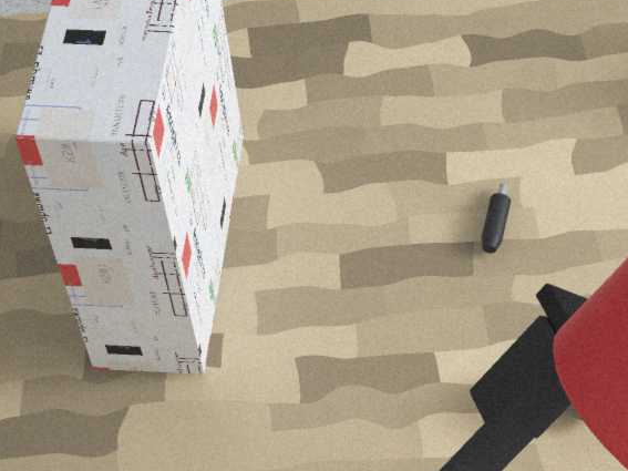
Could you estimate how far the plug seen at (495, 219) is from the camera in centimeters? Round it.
93 cm
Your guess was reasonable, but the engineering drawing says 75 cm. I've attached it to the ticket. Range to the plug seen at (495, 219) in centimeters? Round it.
75 cm
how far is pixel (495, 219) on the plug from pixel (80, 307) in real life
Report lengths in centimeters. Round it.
19 cm
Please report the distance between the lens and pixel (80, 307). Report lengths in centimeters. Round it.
69 cm
